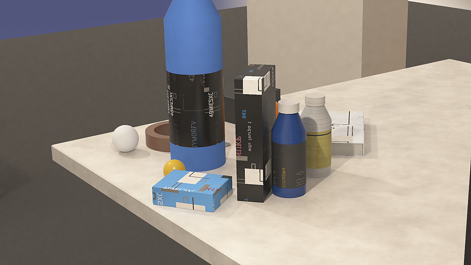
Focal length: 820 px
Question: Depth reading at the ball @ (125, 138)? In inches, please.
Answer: Estimated at 53 inches.

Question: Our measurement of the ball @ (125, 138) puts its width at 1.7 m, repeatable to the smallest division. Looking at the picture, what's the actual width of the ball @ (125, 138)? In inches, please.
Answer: About 1.7 inches, going by the photo. Is 1.7 m a typo?

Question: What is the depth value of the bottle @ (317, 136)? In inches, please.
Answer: 47.8 inches from the camera.

